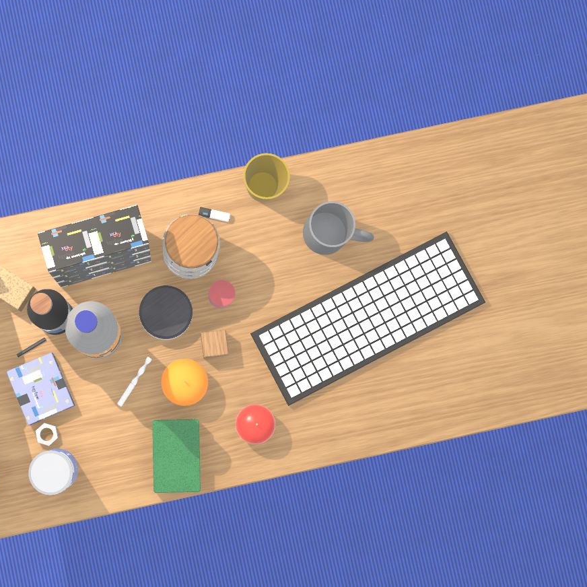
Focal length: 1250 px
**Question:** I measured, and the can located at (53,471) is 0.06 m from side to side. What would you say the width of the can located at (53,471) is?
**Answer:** That's given as 0.06 m.

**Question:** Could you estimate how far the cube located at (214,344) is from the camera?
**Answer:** 1.64 m from the camera.

